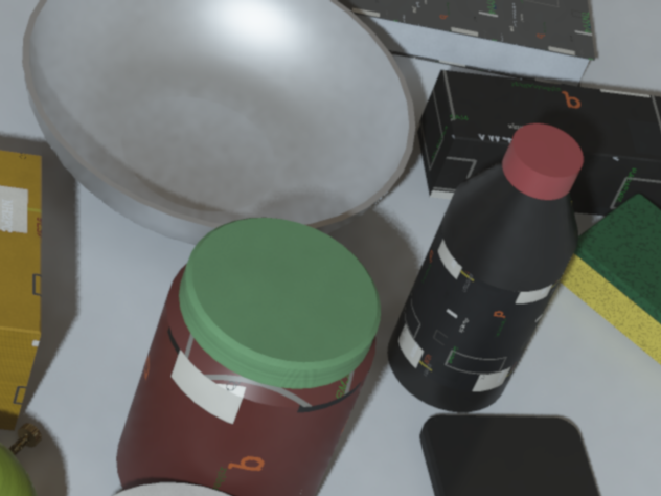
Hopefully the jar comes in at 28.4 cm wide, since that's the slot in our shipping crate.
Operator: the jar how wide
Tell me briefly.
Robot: I'd estimate 8 cm.
